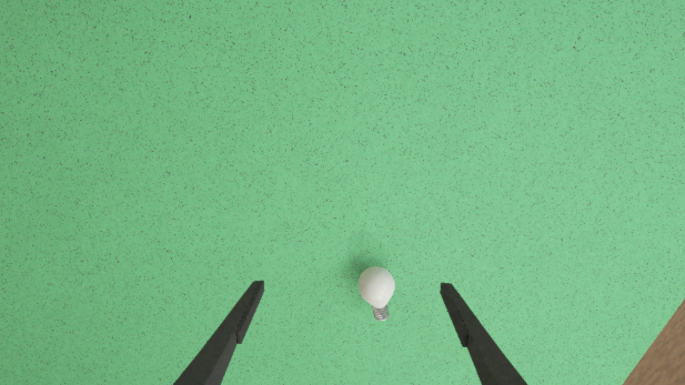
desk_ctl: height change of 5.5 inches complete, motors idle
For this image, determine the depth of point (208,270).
approx. 17 inches
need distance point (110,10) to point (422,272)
approx. 15.2 inches
